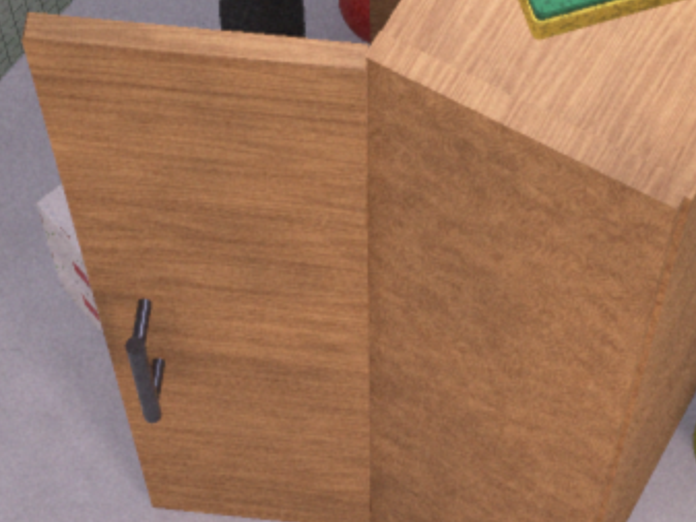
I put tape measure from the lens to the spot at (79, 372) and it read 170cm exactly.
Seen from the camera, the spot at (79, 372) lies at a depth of 170cm.
